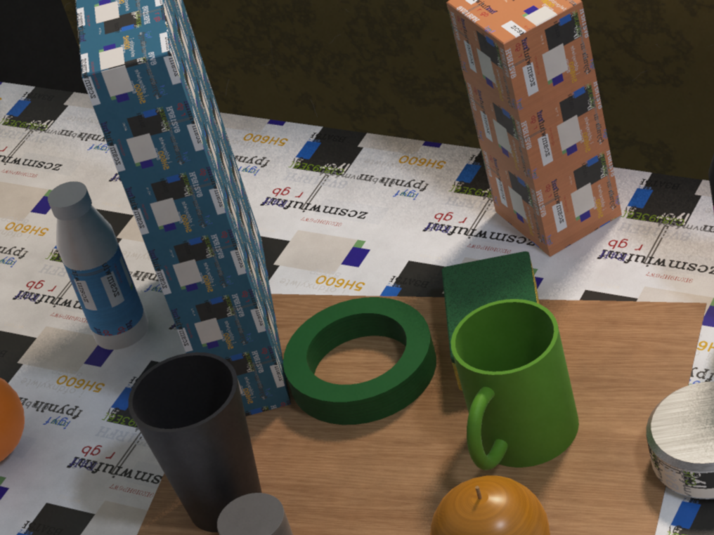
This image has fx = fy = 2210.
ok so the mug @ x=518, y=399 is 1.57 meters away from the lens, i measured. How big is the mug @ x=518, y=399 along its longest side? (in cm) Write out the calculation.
Depth = 157.0 cm (your figure)
Endpoints: (501, 301), (528, 466)
Apparent span = √((528 - 501)² + (466 - 301)²) = 167 px
Actual span = depth × apparent span / focal length = 157.0 × 167 / 2210 = 11.9 cm
